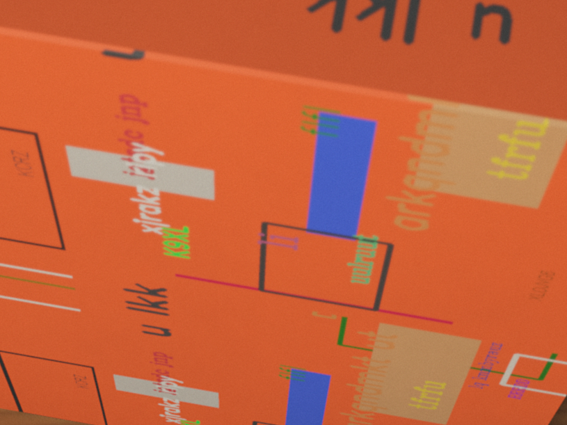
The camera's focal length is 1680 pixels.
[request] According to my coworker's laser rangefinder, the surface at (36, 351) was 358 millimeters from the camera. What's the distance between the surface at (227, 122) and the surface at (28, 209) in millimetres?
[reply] 57 millimeters
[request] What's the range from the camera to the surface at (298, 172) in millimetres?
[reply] 252 millimeters
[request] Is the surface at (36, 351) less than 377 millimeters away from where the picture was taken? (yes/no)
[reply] yes
